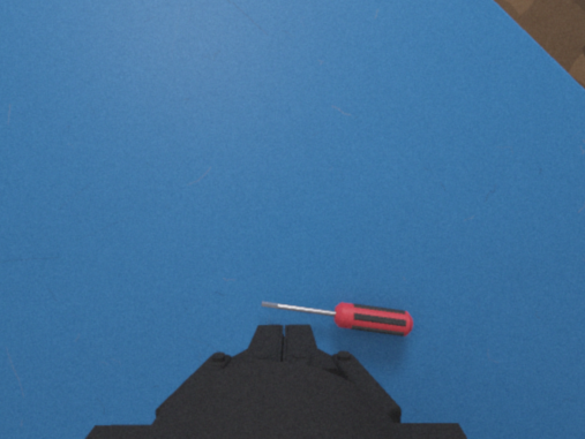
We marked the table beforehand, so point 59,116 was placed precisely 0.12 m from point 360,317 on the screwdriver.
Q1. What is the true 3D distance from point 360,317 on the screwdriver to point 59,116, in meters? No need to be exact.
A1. 0.12 m

